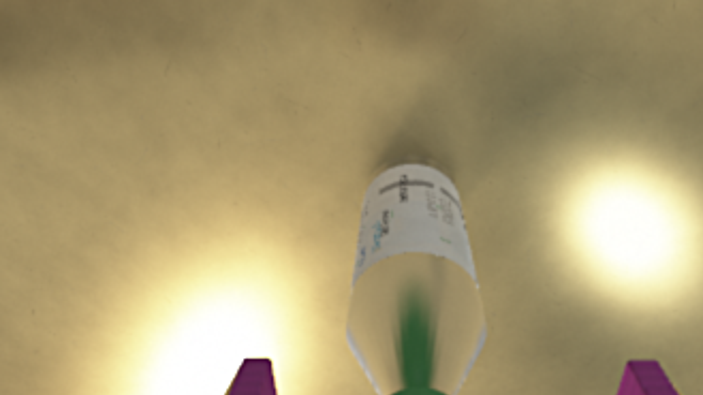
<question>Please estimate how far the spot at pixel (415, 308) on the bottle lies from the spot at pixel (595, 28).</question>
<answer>I get 19.4cm.</answer>
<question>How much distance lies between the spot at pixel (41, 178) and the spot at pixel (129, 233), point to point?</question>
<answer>About 6.4cm apart.</answer>
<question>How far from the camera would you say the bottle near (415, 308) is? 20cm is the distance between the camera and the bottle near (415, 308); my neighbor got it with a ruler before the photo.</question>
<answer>Depth: 20cm.</answer>
